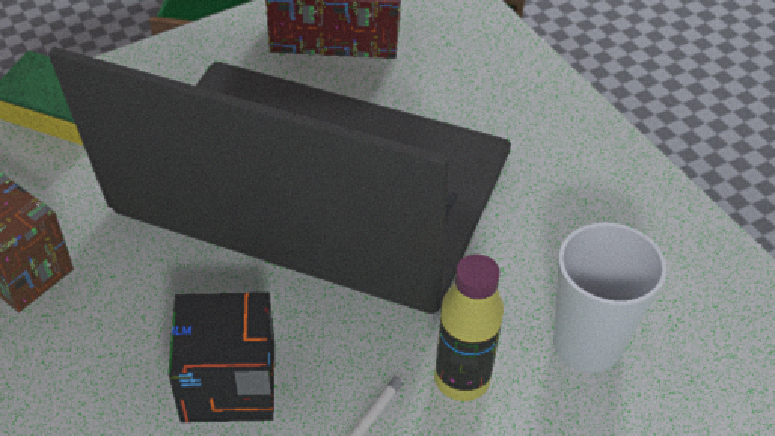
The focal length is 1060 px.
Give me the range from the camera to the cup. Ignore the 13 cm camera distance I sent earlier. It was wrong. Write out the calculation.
Physical size ≈ 6.8 cm
Endpoints: (556, 294), (652, 301)
Size in pixels = √((652 - 556)² + (301 - 294)²) = 96 px
Depth = focal length · physical size / size in pixels = 1060 · 6.8 / 96 = 75.1 cm
